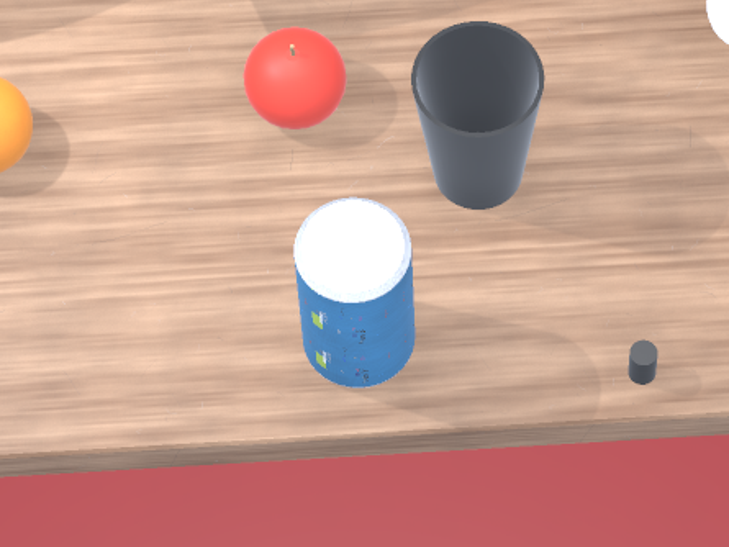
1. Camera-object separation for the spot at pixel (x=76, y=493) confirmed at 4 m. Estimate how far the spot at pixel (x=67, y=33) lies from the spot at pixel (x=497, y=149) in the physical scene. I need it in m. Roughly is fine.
0.4
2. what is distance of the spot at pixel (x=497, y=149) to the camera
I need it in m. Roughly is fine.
3
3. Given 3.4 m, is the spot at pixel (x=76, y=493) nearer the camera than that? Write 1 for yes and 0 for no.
0
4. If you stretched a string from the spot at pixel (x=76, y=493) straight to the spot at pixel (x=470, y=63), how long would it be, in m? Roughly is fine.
1.1
